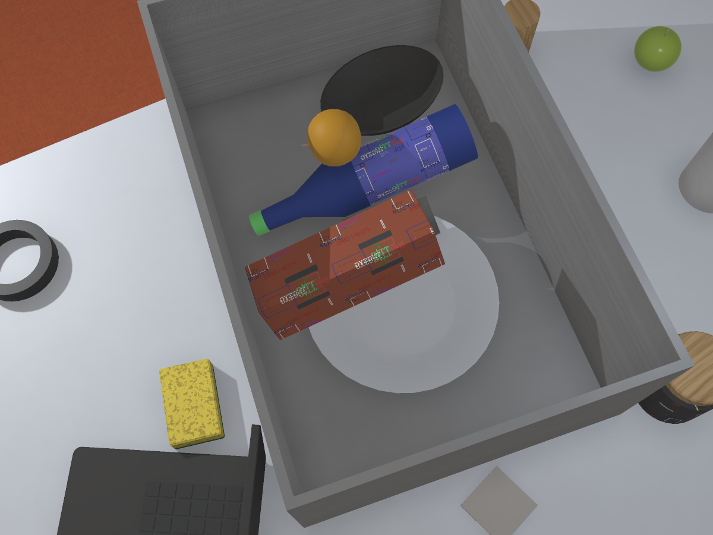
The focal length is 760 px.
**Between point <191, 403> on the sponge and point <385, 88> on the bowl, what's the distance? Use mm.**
approximately 504 millimetres

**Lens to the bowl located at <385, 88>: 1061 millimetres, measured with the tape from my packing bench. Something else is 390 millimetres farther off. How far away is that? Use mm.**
1451 millimetres

